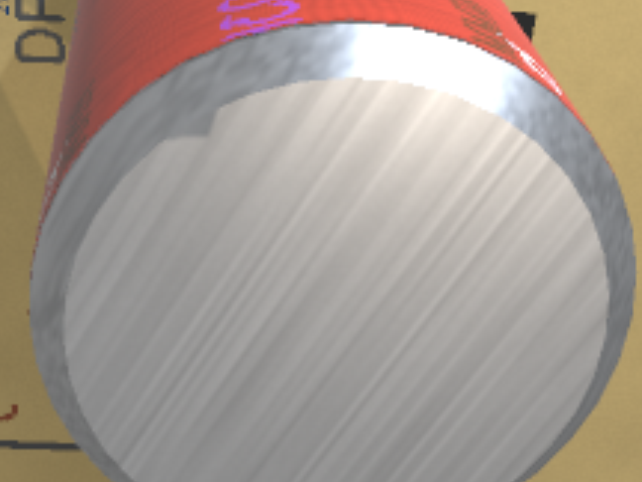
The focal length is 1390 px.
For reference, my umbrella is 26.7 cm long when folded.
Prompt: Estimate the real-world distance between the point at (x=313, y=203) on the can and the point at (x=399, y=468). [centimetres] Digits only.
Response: 3.5

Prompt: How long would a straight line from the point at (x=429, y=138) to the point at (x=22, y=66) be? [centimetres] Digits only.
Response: 13.8

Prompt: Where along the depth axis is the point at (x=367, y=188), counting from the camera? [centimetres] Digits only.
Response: 14.2

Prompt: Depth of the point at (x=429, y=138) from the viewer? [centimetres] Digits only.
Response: 14

